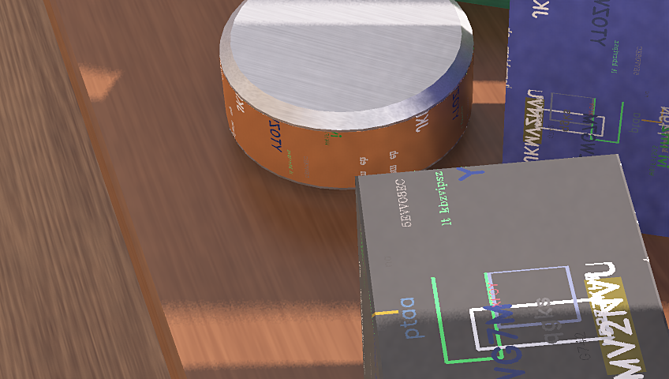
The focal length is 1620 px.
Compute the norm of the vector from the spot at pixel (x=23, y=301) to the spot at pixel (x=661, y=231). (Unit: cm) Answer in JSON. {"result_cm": 93.6}
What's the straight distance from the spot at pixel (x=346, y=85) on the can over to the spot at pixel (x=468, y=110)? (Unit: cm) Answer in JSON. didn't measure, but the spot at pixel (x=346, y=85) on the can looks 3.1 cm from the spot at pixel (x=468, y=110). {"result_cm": 4.9}
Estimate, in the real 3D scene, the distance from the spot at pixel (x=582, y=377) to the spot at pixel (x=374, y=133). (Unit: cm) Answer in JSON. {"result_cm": 16.1}
